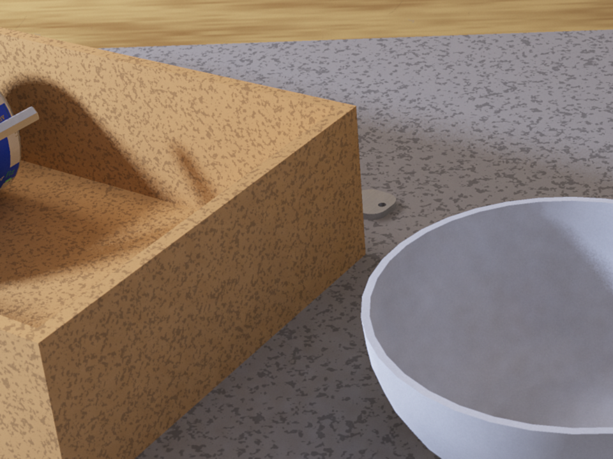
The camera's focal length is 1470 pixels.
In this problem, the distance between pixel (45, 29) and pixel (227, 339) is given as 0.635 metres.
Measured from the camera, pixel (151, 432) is 0.575 metres away.
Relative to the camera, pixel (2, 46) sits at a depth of 0.755 metres.
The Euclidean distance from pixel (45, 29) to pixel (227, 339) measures 0.635 metres.
